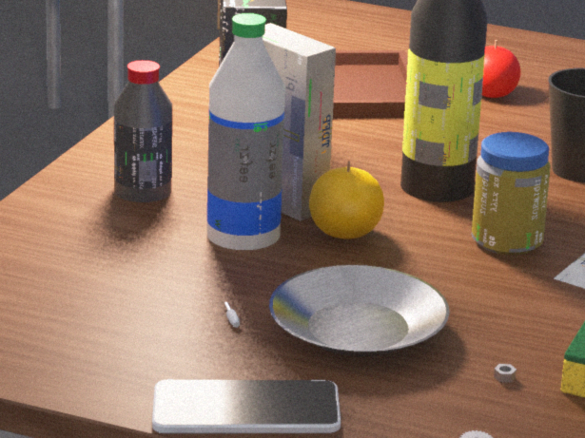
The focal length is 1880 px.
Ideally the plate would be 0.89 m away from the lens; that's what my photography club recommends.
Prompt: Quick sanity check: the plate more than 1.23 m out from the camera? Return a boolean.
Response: true

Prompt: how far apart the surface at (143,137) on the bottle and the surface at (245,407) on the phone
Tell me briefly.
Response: Looks like 0.41 m.

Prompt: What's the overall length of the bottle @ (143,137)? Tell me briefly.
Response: close to 0.14 m

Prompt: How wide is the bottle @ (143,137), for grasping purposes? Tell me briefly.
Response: 0.05 m

